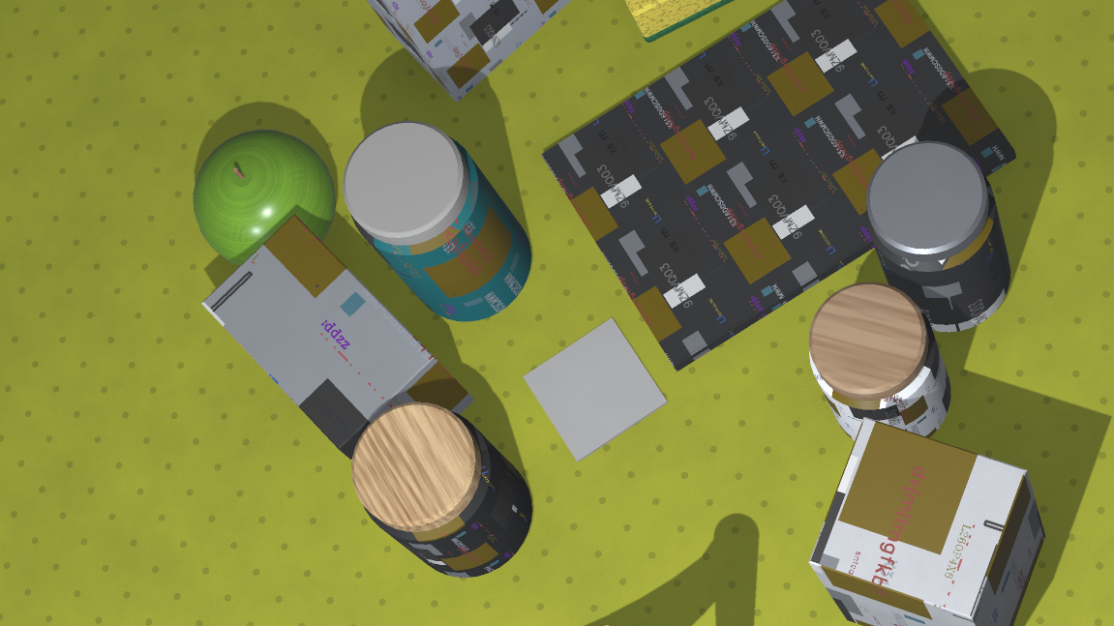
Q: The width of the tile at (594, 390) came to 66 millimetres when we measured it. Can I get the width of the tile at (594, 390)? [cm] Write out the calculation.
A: Real span = 6.6 cm (from the question)
There's nothing to calculate: the width is 6.6 cm.
